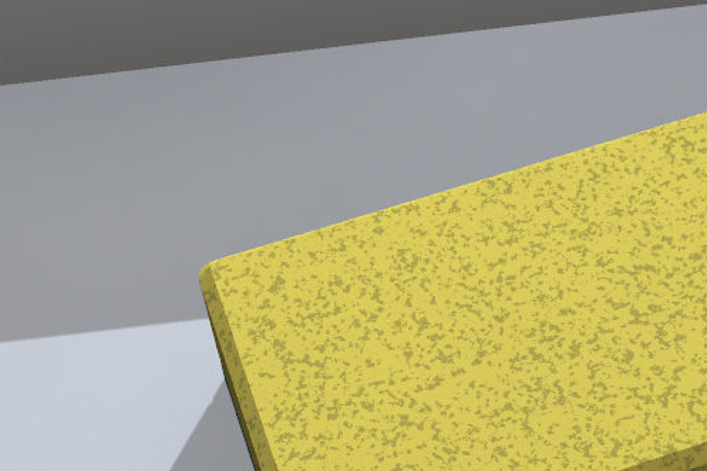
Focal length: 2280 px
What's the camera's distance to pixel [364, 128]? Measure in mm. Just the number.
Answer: 380
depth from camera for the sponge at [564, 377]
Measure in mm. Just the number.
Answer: 311
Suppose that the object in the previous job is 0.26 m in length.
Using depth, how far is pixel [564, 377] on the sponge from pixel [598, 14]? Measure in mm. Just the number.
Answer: 99
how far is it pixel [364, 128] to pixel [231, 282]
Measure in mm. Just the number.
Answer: 61
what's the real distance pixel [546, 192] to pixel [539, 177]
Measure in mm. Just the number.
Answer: 3
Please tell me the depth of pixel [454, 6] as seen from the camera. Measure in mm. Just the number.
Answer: 387
